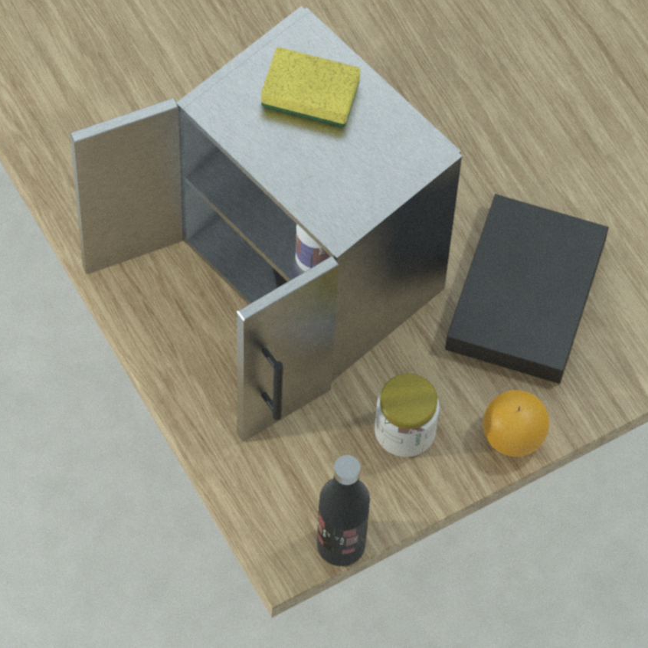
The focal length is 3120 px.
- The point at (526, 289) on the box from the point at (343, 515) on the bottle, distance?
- That's roughly 0.44 m.
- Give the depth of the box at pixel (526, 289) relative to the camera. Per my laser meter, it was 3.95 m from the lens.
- It's 3.95 m away.
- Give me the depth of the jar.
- That's 3.81 m.
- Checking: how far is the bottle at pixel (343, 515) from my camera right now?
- Depth: 3.69 m.
